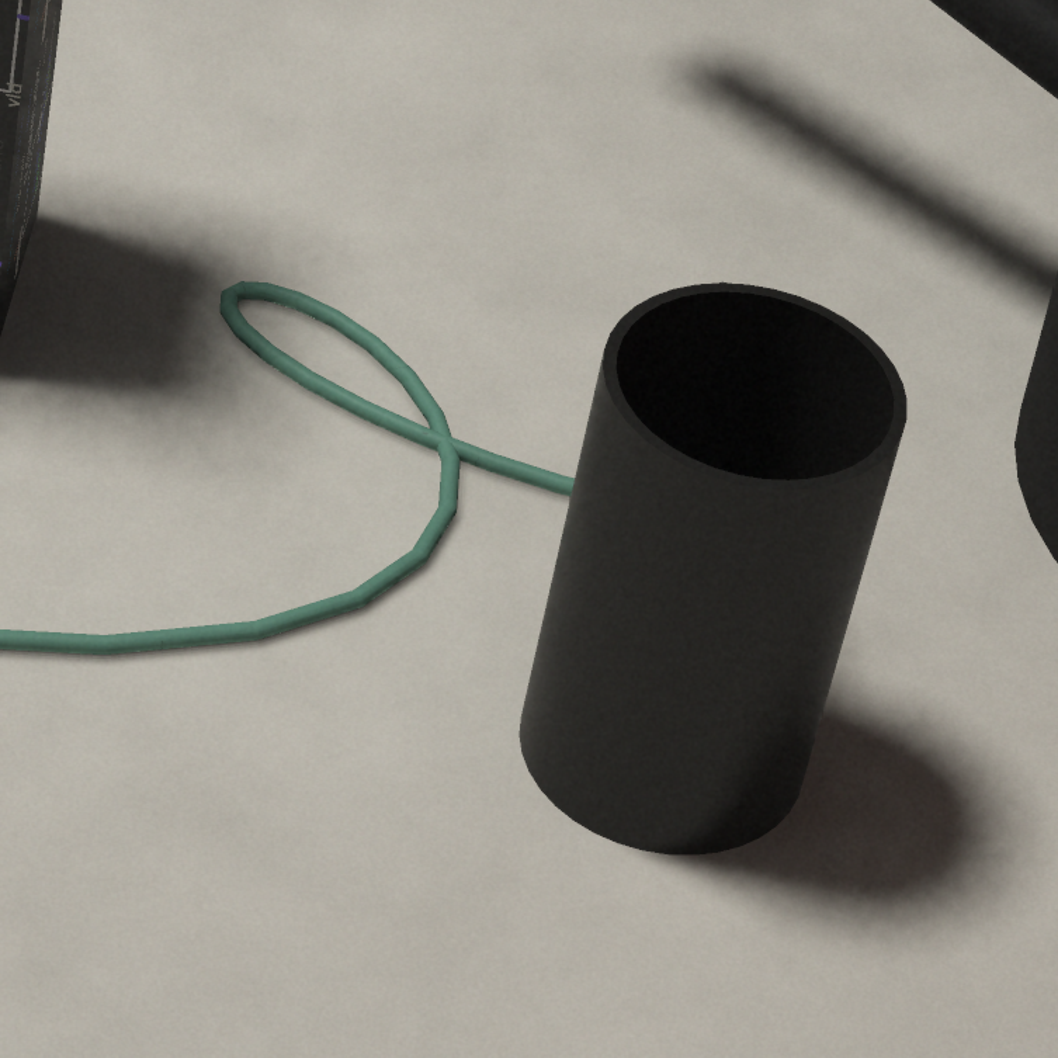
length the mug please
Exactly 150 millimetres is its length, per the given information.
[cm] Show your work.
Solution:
True size = 15.0 cm (given)
No estimate is needed, so the answer is 15.0 cm.
